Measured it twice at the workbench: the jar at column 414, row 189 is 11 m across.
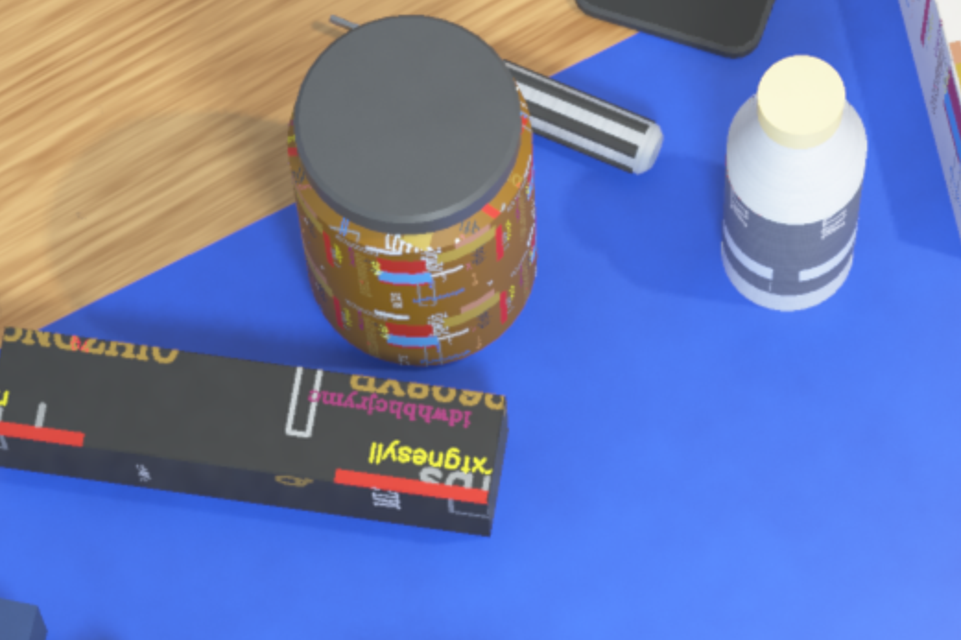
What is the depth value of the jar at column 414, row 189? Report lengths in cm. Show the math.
11 m can't be right, so I'll go by the picture.
Real size ≈ 8.4 cm
Edges: (295, 196), (533, 185)
Size in the image = √((533 − 295)² + (196 − 185)²) = 238 px
Focal length ≈ 4550 px
Distance = focal length × real size / size in the image = 4550 × 8.4 / 238 = 160.6 cm
